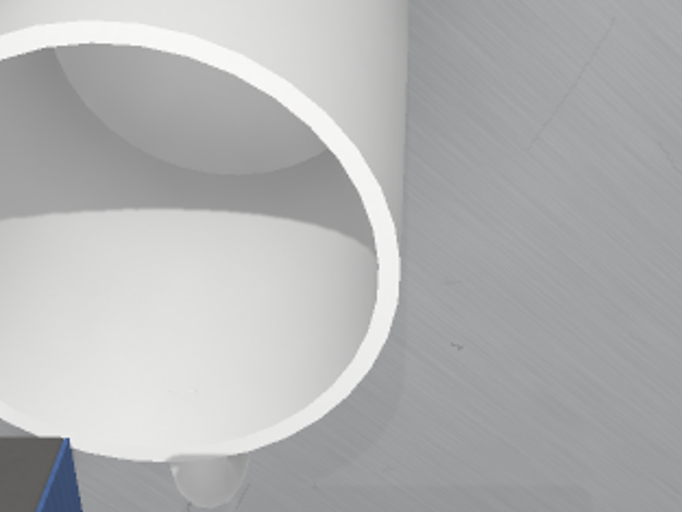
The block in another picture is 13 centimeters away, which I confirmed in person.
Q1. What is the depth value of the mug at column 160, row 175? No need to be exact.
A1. I'd say 25 centimeters.

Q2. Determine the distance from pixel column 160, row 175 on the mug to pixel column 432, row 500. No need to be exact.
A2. I get 12 centimeters.

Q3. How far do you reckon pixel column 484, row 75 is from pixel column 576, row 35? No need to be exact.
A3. Straight line: 2 centimeters.

